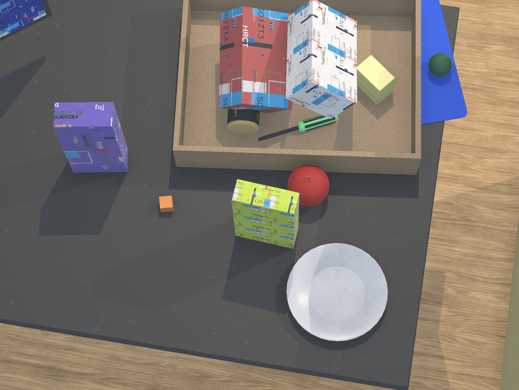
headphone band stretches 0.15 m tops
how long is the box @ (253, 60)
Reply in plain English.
The longest visible dimension of the box @ (253, 60) is 0.16 m.

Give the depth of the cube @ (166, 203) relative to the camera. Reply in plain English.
The camera is separated from the cube @ (166, 203) by 2.06 m.

